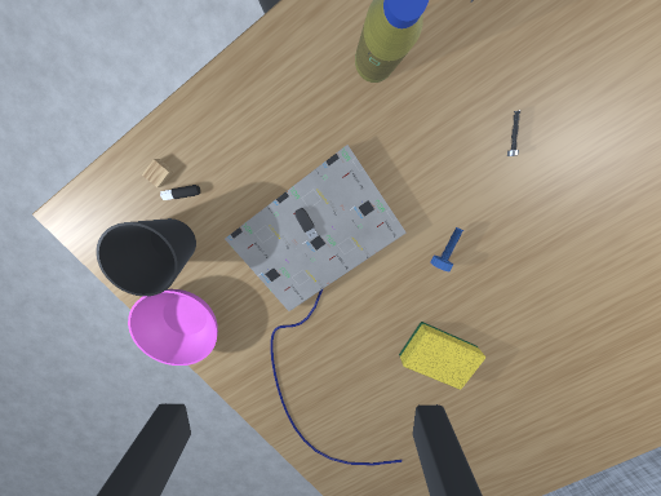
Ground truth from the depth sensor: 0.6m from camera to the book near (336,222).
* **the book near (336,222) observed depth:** 0.6m
